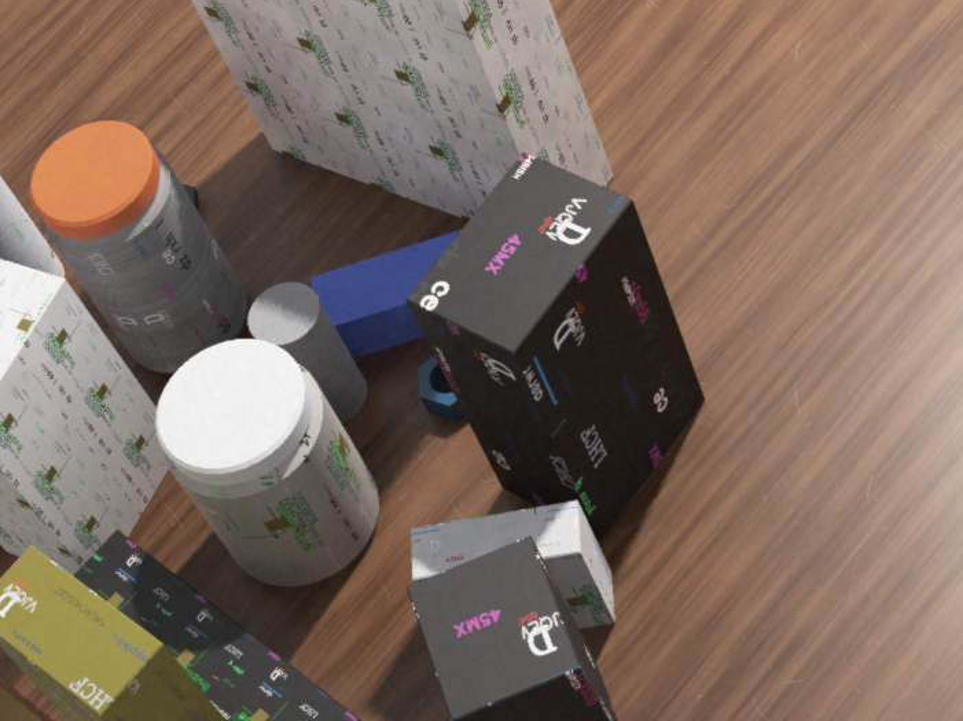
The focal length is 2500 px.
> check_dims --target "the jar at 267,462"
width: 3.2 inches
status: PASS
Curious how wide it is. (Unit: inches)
3.2

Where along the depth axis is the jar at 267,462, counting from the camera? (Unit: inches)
47.2

